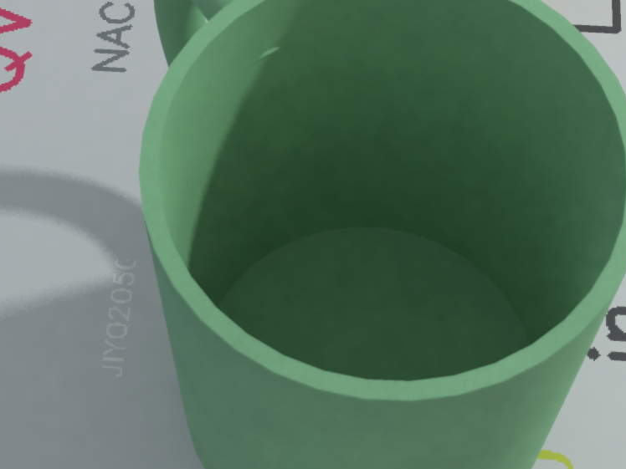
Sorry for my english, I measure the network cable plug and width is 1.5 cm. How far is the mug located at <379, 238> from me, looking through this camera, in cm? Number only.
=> 33.4
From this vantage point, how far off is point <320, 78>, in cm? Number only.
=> 27.5
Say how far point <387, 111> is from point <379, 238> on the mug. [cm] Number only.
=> 5.1
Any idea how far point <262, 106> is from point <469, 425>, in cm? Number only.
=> 7.6
